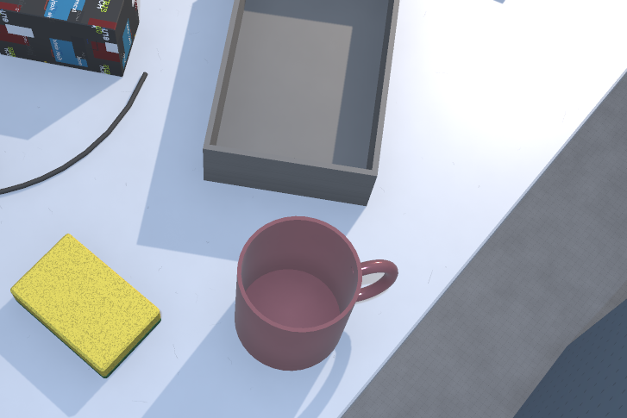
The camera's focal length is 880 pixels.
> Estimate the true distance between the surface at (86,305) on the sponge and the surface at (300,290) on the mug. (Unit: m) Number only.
0.177
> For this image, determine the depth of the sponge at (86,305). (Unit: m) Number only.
0.708
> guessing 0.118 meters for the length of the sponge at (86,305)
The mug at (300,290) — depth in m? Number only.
0.734
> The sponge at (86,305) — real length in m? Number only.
0.108
